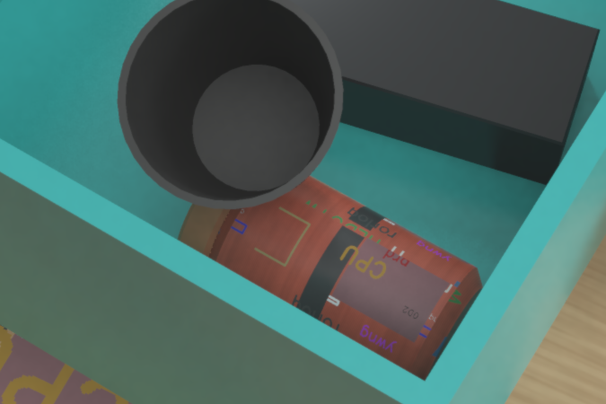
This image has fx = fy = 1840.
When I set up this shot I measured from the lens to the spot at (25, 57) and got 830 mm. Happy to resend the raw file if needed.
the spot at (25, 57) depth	830 mm
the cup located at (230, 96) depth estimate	731 mm
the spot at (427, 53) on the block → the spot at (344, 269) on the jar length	119 mm
